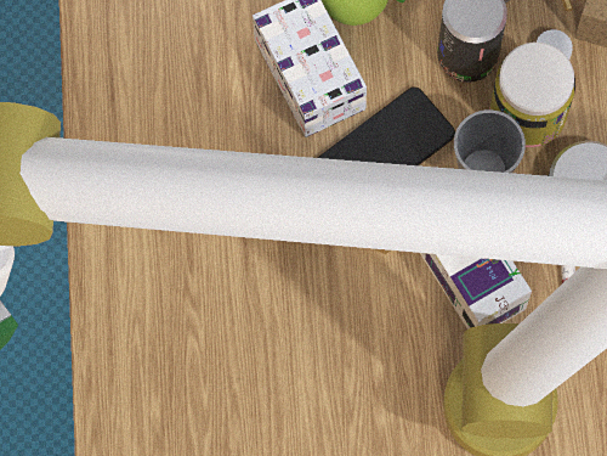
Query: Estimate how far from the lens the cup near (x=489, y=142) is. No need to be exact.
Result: 2.3m
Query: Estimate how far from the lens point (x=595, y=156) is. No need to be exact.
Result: 2.3m
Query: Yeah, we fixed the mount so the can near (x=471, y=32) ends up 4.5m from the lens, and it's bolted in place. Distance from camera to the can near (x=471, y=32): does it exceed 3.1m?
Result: yes
